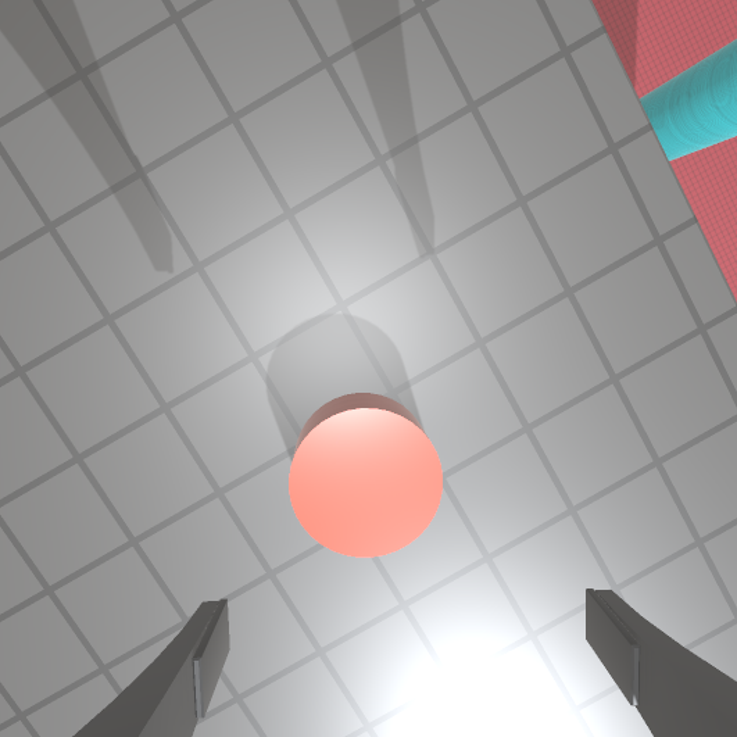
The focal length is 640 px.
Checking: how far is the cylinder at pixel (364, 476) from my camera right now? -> 8.9 inches.
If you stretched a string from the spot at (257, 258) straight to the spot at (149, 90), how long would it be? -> 2.8 inches.
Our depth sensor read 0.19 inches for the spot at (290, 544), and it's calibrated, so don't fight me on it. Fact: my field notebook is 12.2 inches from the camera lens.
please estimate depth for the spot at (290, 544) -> That 0.19 inches doesn't fit this picture. I'd estimate 10.3 inches.
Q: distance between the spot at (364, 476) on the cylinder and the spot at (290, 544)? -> 2.3 inches.
